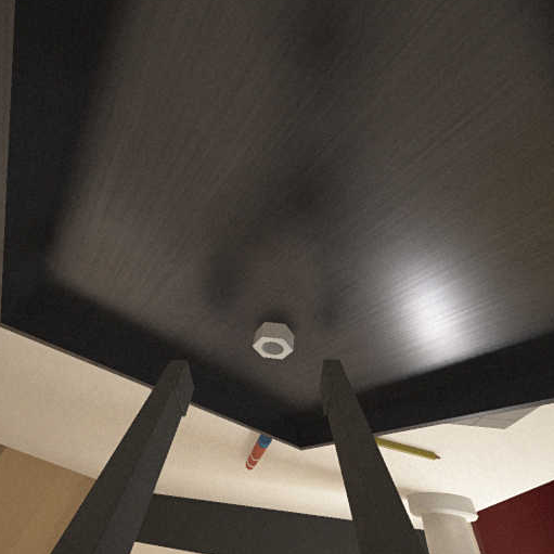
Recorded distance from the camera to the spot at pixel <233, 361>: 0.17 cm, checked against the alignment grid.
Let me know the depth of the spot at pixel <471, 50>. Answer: 0.06 m
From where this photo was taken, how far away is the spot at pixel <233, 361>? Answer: 0.17 cm can't be right. It looks like about 0.17 m.
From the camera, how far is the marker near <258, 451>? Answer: 0.27 m
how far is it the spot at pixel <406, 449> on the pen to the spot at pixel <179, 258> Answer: 0.27 m
